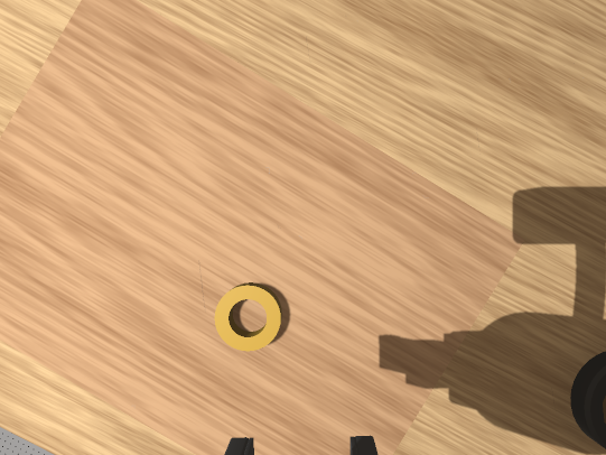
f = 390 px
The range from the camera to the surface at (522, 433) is 34 centimeters.
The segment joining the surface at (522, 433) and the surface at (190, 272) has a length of 33 centimeters.
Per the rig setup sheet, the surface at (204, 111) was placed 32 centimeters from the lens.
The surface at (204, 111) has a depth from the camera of 32 centimeters.
